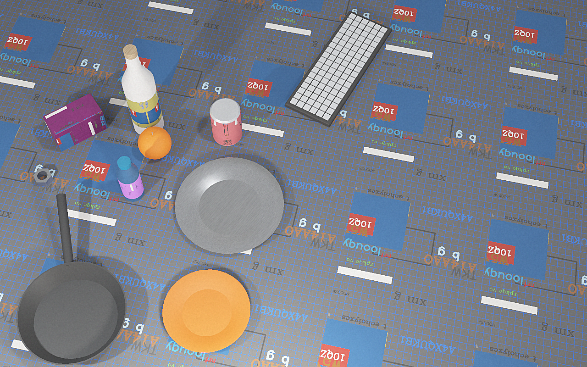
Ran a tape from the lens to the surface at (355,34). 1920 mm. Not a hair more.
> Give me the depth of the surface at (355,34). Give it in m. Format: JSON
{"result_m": 1.92}
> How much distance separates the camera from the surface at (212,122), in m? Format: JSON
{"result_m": 1.73}
